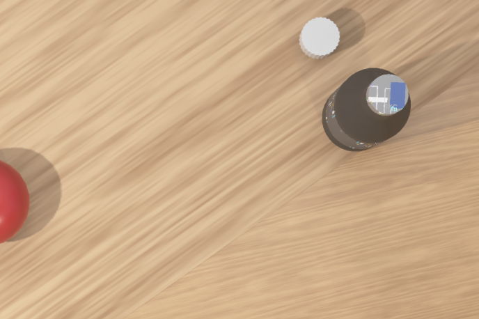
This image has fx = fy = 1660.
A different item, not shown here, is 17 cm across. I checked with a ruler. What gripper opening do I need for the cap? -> 3 cm
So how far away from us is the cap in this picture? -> 145 cm
